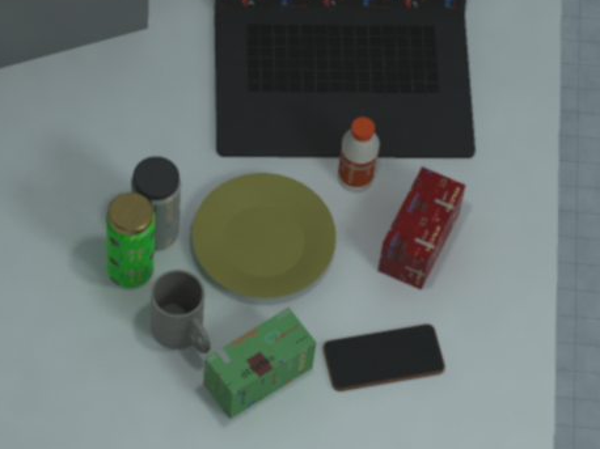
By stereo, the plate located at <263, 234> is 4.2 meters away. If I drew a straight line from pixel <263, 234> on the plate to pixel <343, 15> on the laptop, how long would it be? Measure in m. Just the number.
0.47
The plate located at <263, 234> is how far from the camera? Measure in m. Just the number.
4.2
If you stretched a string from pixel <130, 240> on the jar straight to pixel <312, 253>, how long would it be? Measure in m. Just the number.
0.35
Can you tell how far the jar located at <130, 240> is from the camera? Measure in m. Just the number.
3.99
